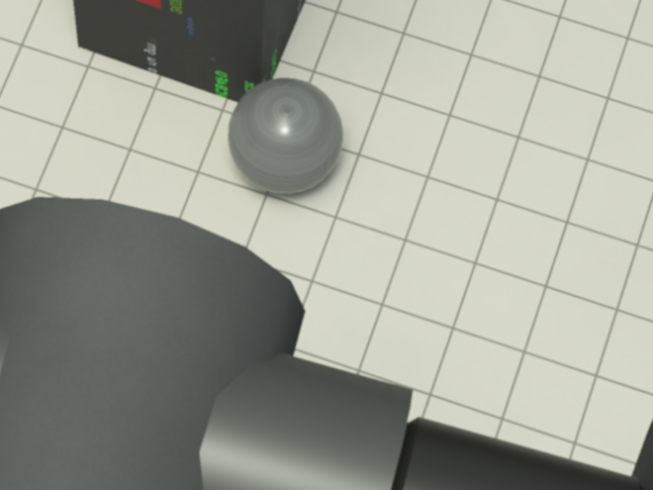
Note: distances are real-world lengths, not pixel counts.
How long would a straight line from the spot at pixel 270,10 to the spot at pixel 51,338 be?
28.2 cm.
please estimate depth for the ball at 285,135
84.3 cm.
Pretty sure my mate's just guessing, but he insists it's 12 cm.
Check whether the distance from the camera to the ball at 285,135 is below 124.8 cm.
Yes.
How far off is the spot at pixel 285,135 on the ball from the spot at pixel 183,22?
5.2 cm.
